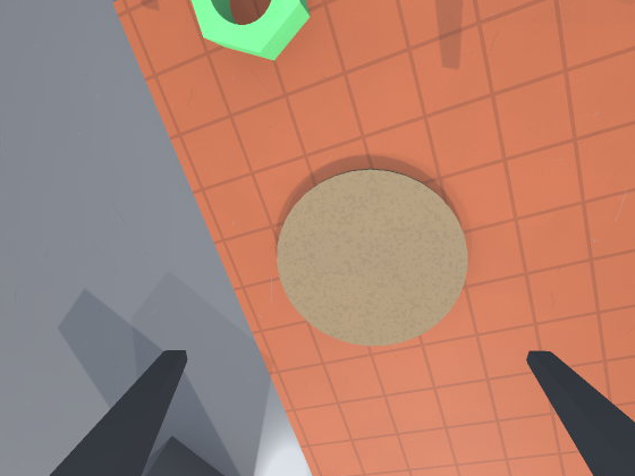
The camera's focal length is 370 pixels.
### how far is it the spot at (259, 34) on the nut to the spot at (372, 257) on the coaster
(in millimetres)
103

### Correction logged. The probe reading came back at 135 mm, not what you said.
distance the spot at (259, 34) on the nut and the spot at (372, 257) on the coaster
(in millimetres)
135

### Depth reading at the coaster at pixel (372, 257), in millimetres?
226

